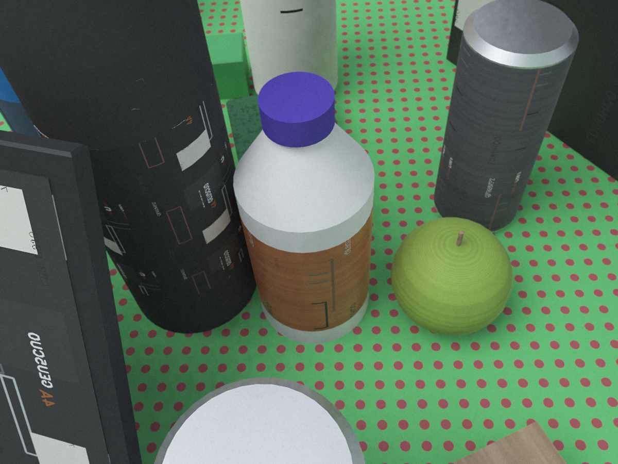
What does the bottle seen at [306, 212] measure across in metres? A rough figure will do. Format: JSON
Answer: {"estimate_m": 0.06}
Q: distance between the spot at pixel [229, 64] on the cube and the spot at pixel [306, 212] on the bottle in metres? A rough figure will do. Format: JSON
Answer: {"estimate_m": 0.23}
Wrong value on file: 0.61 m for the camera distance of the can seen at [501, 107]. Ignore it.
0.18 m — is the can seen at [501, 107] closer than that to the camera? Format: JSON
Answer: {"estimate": false}
